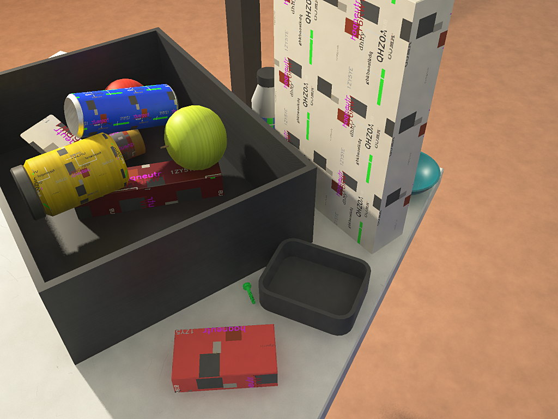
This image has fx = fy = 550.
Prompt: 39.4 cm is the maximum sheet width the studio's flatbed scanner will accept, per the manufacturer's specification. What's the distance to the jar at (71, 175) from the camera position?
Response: Around 61.9 cm.

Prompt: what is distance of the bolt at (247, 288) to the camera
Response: Around 61.6 cm.

